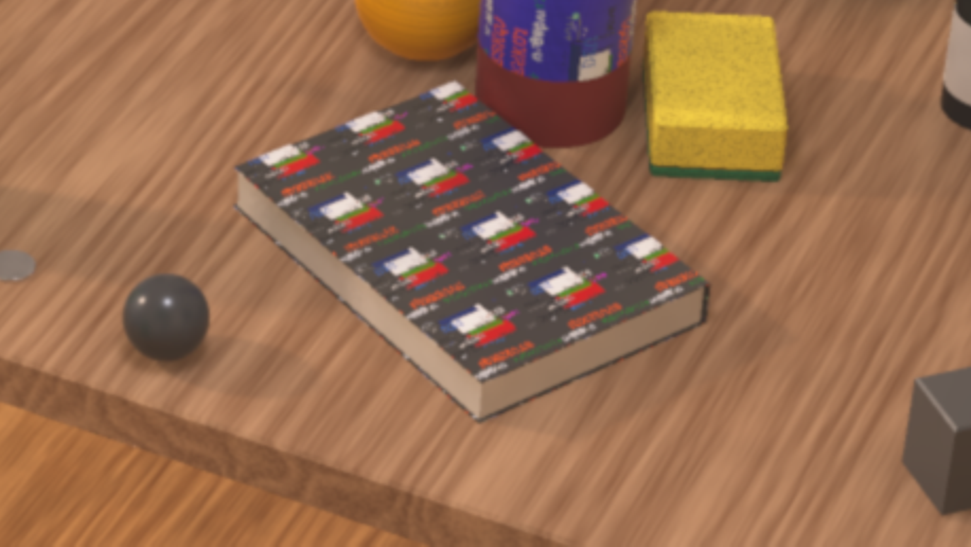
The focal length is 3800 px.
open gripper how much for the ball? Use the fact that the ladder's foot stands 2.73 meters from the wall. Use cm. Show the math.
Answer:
Depth ~ 169.6 cm
Edges: (124, 318), (208, 318)
Apparent size = 208 - 124 = 84 px
Real size = depth * apparent size / focal length = 169.6 * 84 / 3800 = 3.7 cm
